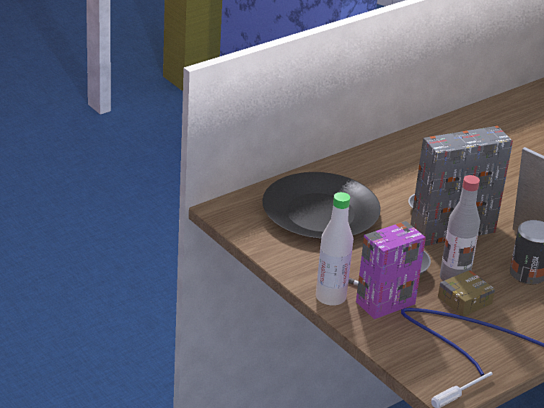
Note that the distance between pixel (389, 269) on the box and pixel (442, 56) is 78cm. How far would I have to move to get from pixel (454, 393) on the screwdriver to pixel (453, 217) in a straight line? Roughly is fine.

Approximately 38cm

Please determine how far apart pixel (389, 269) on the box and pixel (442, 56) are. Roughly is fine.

78cm

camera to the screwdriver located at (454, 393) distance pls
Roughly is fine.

Approximately 245cm

